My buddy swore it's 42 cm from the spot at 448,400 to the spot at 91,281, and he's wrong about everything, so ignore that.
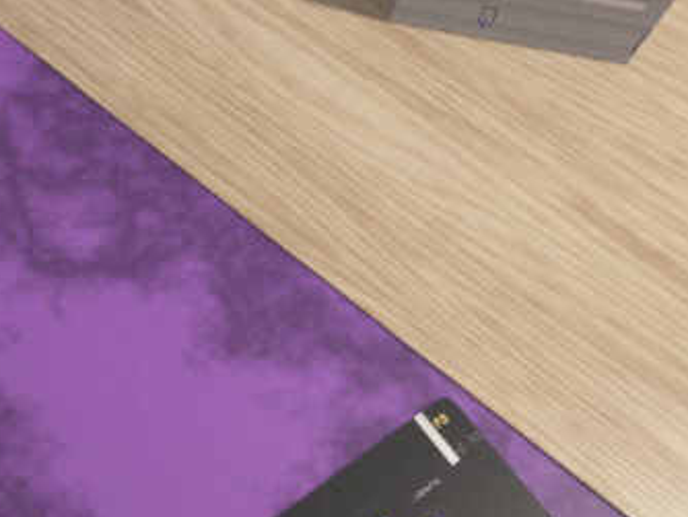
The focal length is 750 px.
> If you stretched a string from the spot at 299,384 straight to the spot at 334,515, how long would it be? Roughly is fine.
around 4 cm
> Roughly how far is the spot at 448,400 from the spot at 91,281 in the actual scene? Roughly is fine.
around 12 cm
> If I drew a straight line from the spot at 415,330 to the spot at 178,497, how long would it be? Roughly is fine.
around 9 cm
